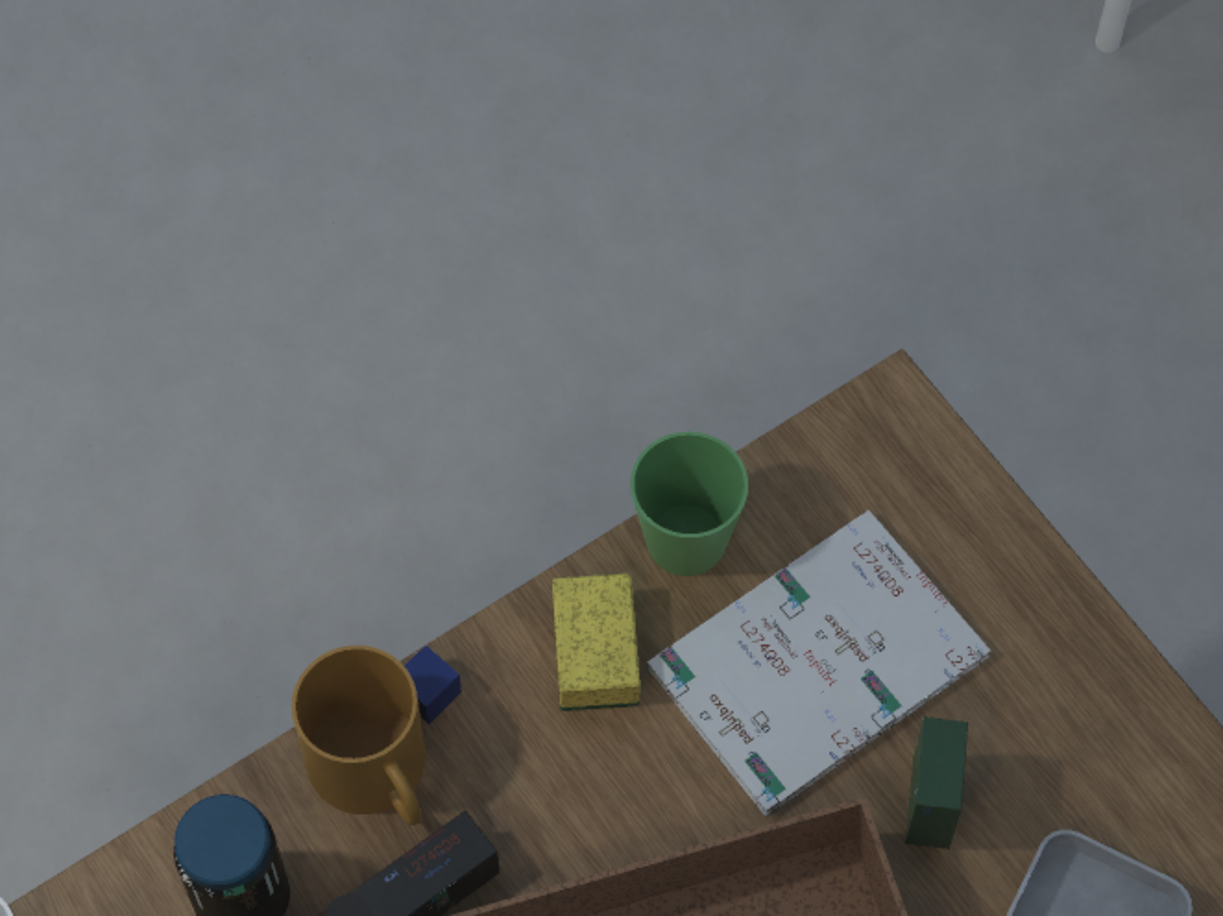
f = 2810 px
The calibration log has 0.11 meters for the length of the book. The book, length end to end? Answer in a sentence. It's 0.11 meters long.
